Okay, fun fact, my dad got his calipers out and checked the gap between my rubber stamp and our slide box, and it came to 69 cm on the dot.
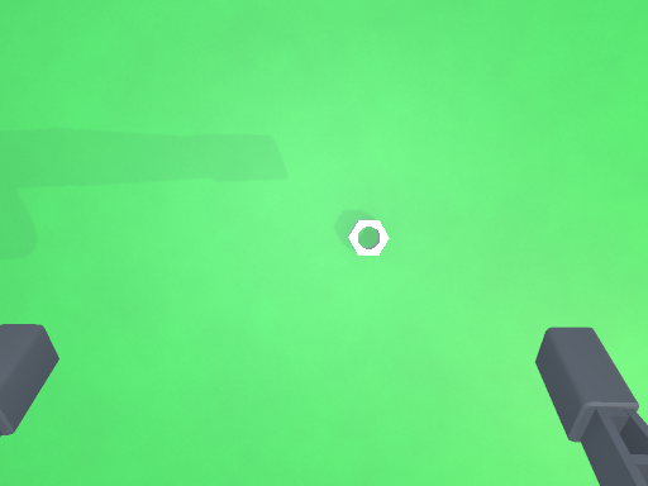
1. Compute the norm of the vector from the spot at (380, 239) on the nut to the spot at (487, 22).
9 cm
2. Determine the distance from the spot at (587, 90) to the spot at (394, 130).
7 cm
